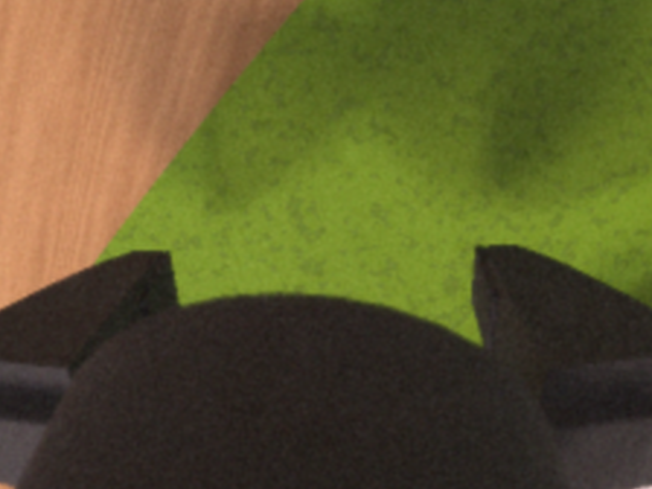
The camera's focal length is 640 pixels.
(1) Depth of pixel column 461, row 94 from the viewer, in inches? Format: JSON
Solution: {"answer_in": 6}
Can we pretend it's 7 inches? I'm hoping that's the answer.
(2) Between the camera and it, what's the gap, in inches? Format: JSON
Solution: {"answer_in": 6}
